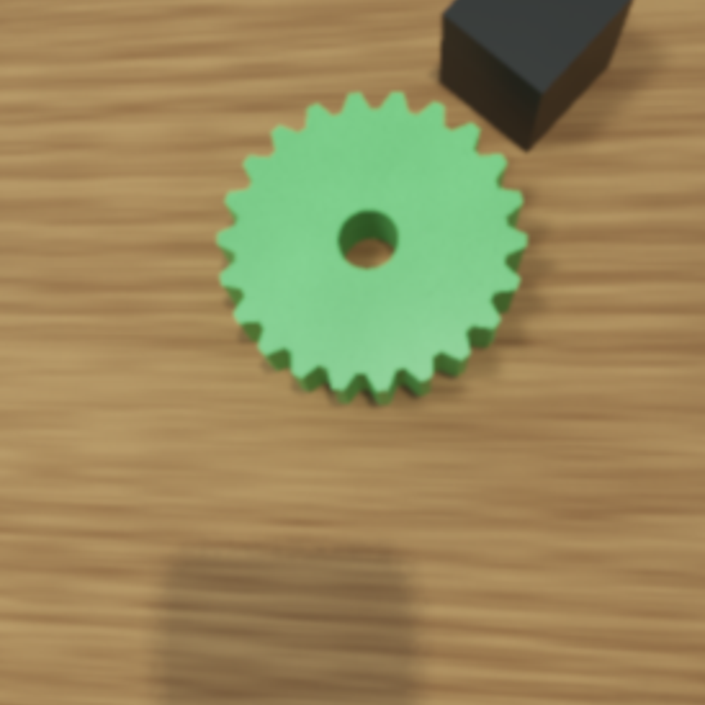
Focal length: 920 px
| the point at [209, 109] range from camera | 20 cm |
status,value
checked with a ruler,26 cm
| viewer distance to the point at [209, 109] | 26 cm |
